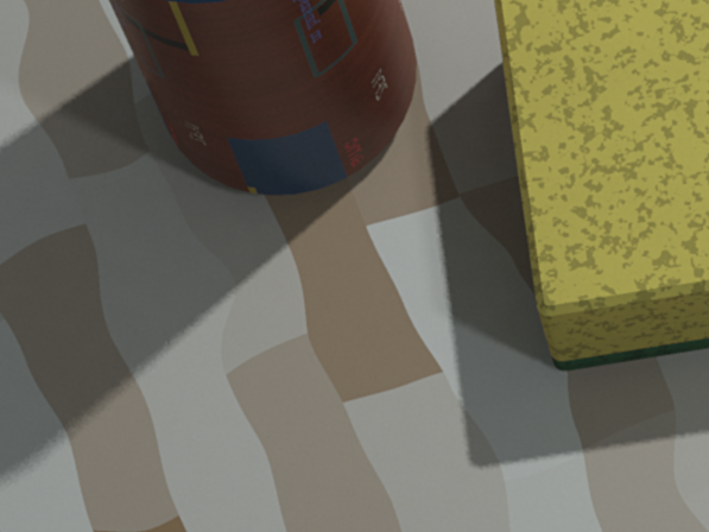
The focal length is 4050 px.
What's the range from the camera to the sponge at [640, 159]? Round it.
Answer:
Approximately 102 cm.
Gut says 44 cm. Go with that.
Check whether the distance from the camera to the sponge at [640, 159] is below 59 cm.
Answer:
Nope.
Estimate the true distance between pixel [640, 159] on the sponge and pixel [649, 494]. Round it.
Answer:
Approximately 8 cm.
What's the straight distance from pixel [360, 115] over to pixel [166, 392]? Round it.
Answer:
Approximately 9 cm.
